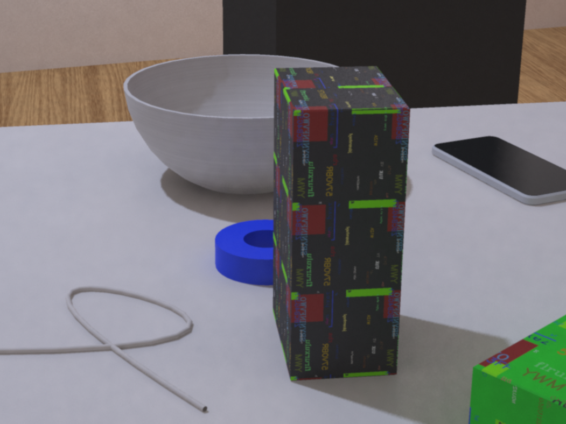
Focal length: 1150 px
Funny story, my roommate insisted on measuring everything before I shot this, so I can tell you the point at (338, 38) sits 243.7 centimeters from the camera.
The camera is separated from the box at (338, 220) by 79.7 centimeters.
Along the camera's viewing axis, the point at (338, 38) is 243.7 centimeters out.
